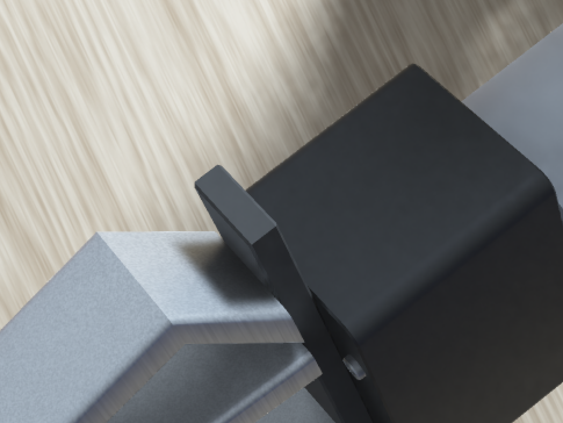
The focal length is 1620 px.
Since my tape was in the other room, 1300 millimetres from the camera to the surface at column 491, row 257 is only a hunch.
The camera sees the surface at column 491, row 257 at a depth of 288 millimetres.
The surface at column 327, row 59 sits 686 millimetres from the camera.
